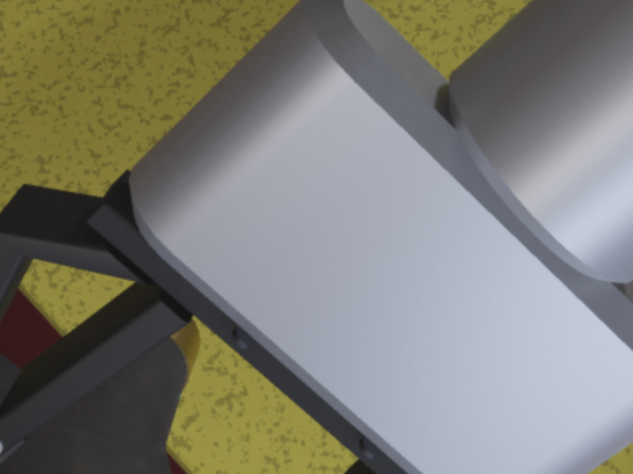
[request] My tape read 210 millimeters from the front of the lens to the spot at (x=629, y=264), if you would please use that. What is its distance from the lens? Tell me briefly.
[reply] Depth: 210 millimeters.
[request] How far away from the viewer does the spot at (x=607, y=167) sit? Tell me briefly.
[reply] 197 millimeters from the camera.
